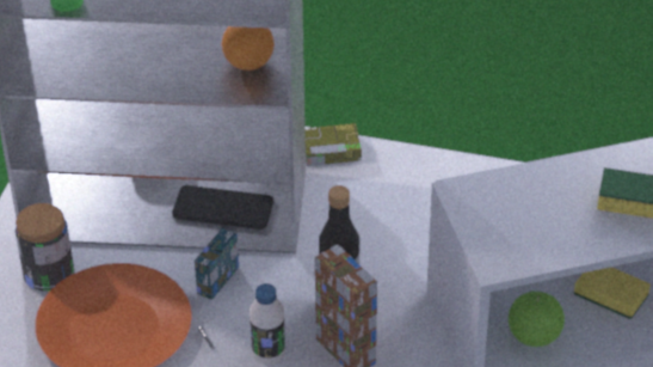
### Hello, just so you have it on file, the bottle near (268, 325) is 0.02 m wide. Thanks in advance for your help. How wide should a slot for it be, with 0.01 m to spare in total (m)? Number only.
0.03

